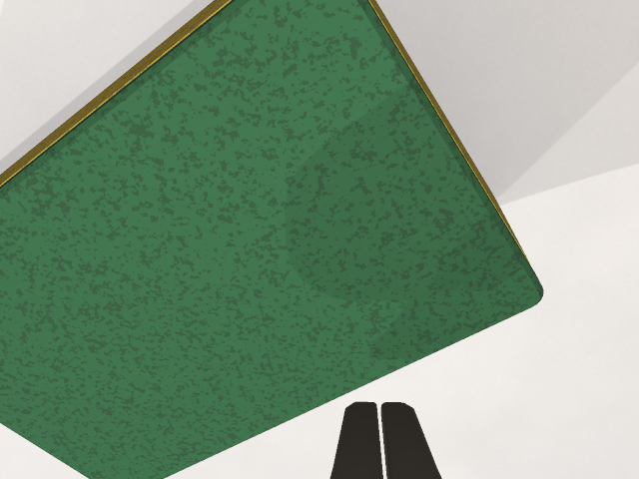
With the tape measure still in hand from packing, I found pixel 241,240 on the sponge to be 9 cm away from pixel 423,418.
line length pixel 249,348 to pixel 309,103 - 4 cm
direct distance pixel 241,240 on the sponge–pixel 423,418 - 9 cm
